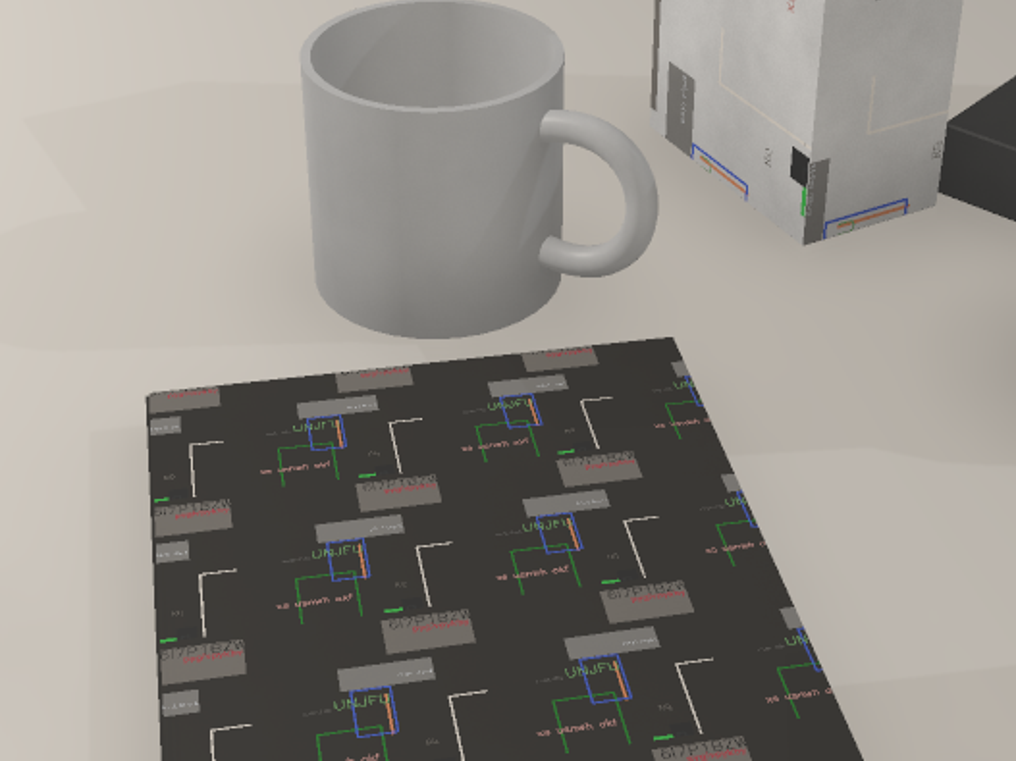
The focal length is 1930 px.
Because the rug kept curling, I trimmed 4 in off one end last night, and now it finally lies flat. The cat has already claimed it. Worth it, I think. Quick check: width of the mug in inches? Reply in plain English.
4 in or so.
